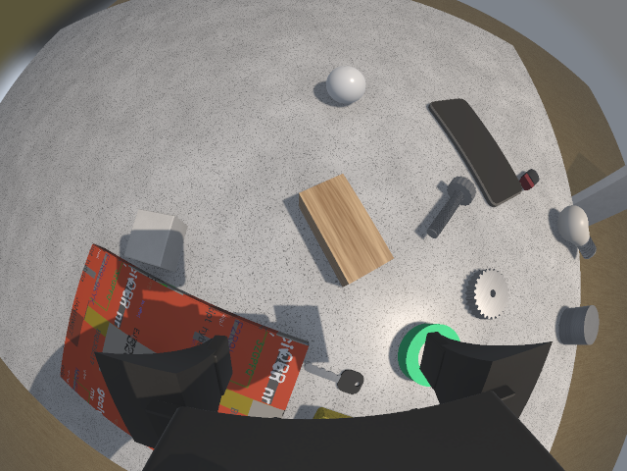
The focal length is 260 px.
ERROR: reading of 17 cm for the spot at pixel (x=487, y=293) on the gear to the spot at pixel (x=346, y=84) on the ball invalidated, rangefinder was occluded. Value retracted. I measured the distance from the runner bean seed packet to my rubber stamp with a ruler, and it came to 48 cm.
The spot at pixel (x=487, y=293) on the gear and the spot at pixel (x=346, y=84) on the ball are 24 cm apart.
